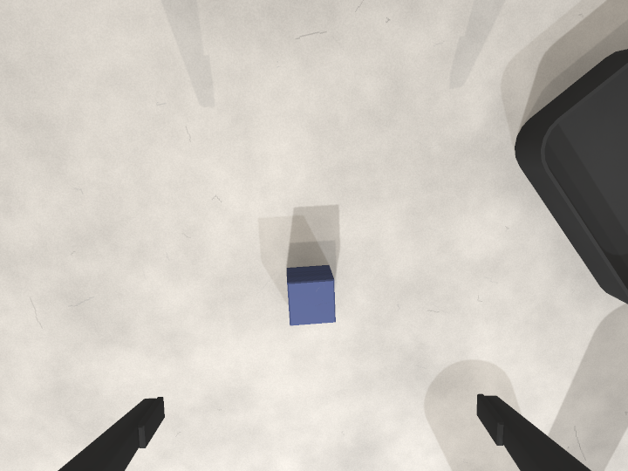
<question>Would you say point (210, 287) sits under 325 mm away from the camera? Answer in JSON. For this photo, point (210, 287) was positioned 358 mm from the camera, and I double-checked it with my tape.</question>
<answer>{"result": false}</answer>
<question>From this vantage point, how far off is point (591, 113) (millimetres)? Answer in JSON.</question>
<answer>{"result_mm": 342}</answer>
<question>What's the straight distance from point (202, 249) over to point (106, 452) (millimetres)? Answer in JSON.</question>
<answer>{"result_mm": 216}</answer>
